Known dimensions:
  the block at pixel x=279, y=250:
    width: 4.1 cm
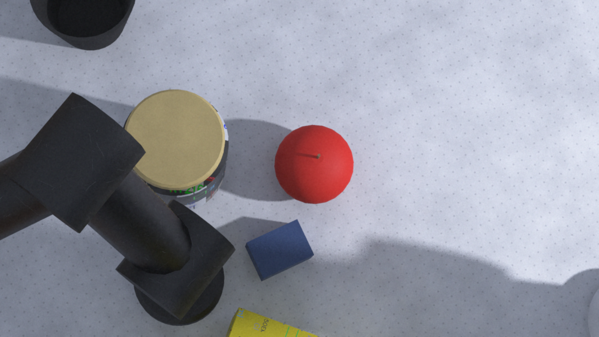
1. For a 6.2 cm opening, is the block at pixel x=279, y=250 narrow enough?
Yes
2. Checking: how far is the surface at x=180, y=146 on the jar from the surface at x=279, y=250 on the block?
About 16.4 cm
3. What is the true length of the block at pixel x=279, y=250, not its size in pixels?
About 5.9 cm
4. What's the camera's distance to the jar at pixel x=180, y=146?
About 106.3 cm
